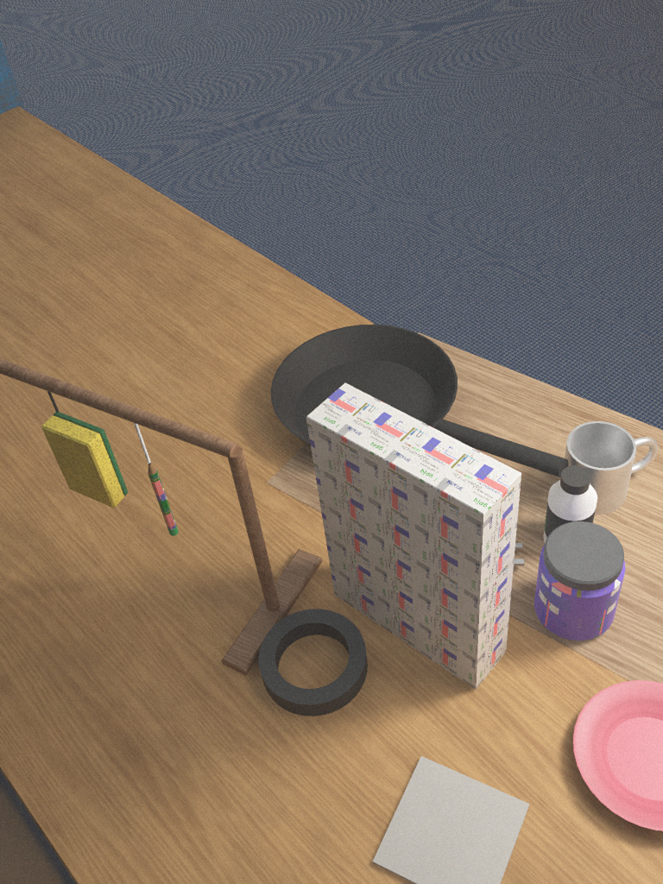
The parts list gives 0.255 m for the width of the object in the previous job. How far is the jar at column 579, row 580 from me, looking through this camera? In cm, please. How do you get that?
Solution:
Physical size ≈ 7.9 cm
Opposite edges: (538, 572), (620, 589)
Size in the image = √((620 − 538)² + (589 − 572)²) = 84 px
Focal length ≈ 910 px
Depth = focal length × physical size / size in the image = 910 × 7.9 / 84 = 85.6 cm
